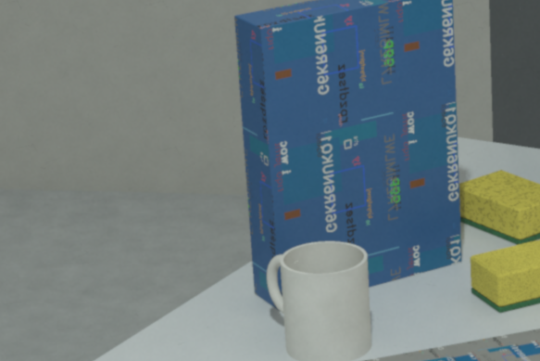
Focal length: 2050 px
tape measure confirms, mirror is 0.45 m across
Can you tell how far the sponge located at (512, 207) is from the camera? 2.1 m
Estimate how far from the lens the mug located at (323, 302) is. 1.85 m
